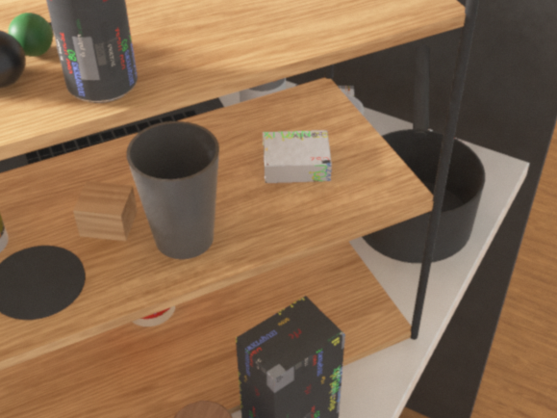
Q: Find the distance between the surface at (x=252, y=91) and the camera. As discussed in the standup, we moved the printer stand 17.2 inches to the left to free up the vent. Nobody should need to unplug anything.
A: 49.5 inches.
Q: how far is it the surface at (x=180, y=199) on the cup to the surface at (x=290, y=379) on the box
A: 8.3 inches.
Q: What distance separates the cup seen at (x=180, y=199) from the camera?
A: 29.8 inches.
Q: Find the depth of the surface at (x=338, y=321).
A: 41.4 inches.
